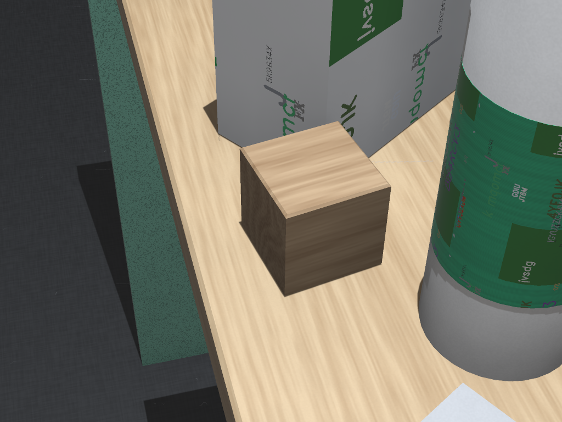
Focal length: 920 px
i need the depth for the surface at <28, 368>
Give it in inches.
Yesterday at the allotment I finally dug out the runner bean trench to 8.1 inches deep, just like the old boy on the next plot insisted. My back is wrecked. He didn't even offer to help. 44.7 inches
